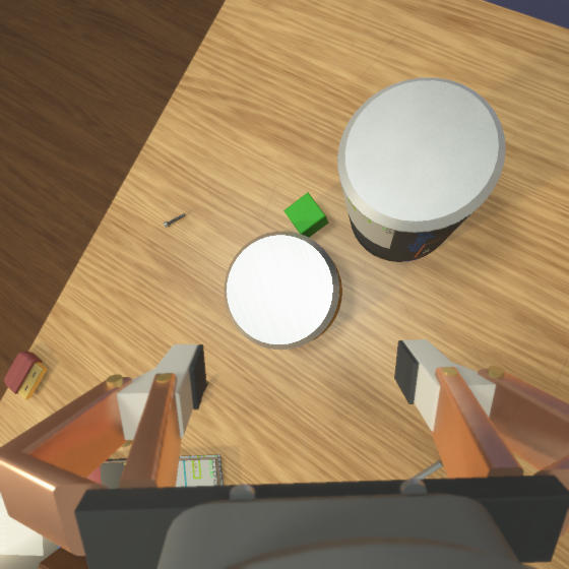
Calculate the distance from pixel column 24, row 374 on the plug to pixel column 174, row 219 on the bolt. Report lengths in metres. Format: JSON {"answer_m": 0.198}
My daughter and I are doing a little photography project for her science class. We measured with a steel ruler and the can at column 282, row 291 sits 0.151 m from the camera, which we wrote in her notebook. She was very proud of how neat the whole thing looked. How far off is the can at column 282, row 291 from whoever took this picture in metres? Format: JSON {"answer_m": 0.151}
